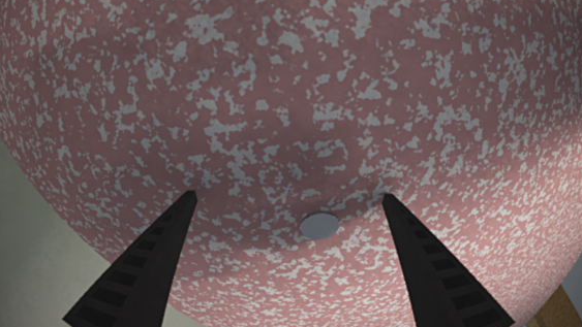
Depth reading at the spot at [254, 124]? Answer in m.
0.092 m
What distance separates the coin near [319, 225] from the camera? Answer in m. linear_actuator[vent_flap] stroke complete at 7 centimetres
0.117 m
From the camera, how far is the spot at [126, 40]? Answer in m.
0.072 m
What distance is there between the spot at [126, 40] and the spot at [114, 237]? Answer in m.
0.123 m
